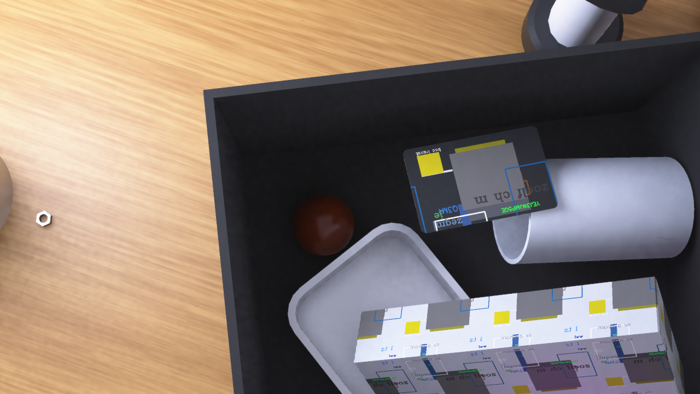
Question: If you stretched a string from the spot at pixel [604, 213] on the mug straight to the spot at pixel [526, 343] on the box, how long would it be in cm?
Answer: 11.7

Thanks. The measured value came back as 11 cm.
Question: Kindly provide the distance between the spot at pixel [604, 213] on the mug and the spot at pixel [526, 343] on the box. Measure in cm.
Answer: 11

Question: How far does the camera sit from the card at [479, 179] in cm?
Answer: 60.7

